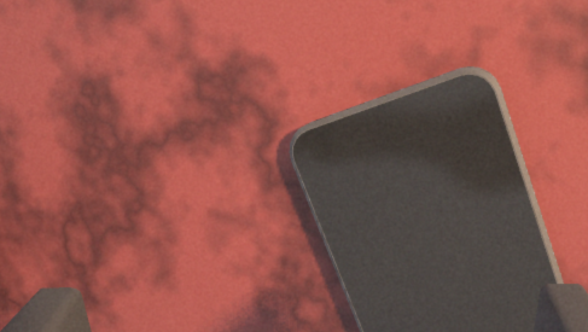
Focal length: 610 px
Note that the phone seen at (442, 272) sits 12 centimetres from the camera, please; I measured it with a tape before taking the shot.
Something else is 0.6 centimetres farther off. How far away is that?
12.6 centimetres
